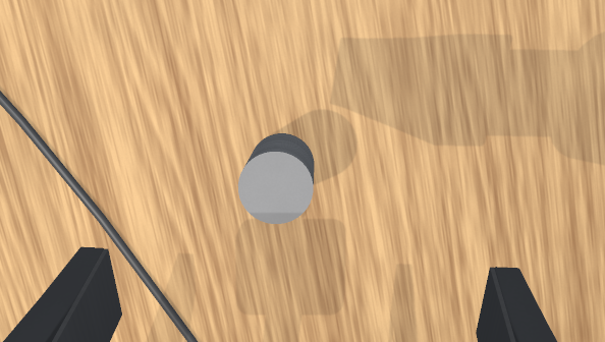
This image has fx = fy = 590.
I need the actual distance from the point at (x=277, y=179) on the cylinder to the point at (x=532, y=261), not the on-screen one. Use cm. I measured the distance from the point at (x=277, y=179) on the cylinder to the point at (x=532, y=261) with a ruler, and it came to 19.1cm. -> 19.1
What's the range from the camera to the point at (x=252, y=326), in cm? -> 41.5
